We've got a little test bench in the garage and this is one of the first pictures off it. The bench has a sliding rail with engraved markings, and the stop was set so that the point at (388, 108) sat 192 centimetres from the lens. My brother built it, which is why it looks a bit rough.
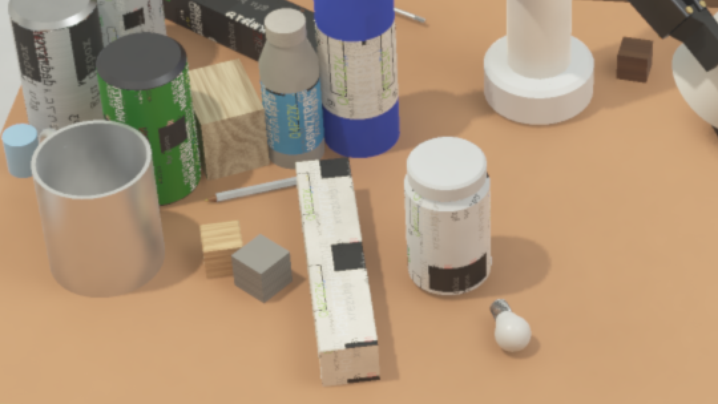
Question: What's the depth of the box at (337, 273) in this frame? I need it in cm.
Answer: 178

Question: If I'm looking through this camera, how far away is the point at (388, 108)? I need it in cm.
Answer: 192

